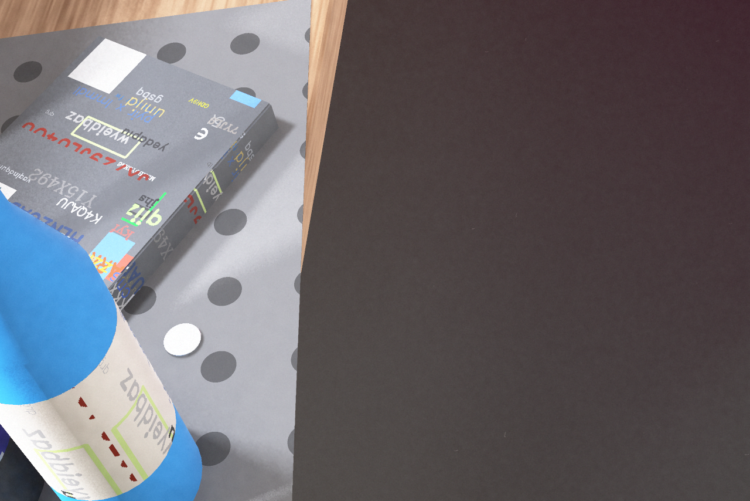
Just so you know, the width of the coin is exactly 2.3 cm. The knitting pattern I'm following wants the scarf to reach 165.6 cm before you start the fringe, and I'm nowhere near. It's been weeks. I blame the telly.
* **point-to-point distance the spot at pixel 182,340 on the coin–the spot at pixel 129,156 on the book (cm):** 14.1
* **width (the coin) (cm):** 2.3
